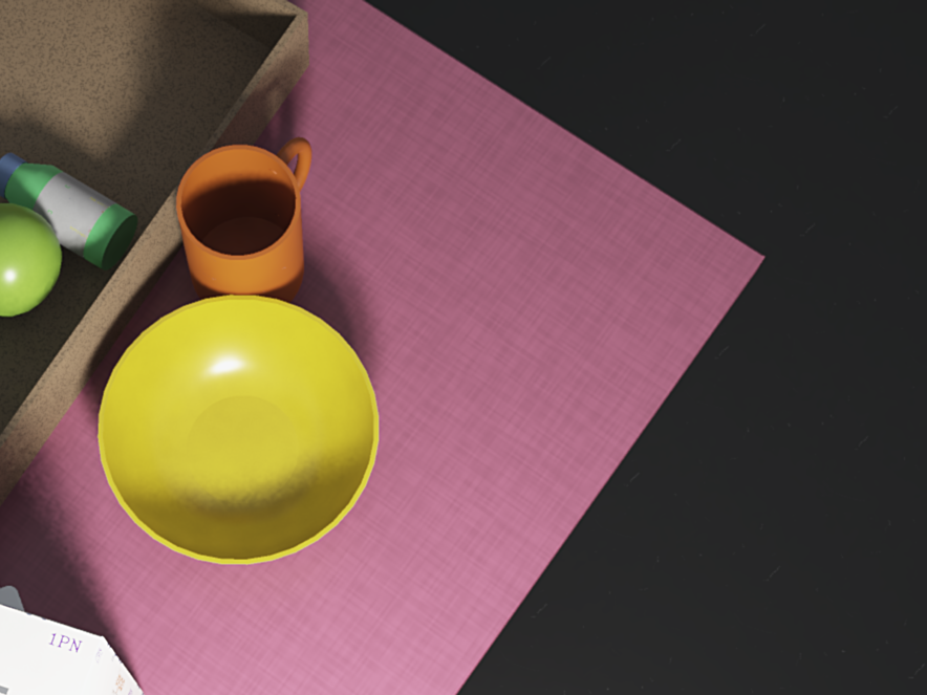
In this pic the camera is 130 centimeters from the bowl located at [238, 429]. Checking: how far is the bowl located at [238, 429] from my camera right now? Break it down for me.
Depth = 130.0 cm (your figure)
So the depth is 130.0 cm.
